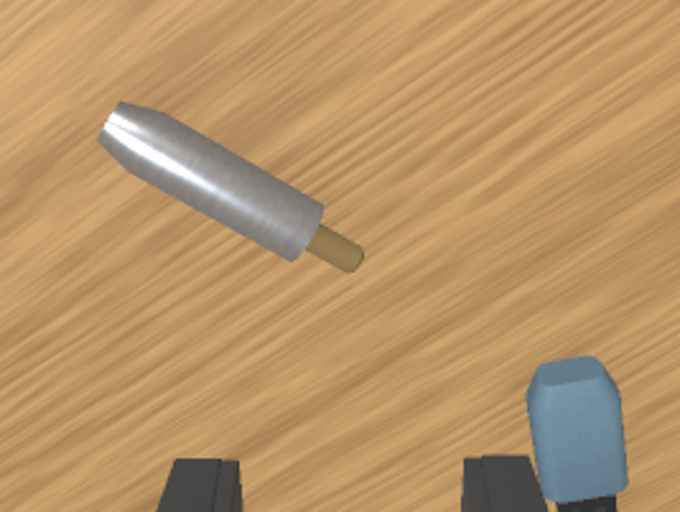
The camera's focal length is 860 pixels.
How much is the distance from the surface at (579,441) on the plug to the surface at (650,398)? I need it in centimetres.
2 cm
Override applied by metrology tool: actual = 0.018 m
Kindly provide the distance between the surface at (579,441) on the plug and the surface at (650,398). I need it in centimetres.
1.8 cm
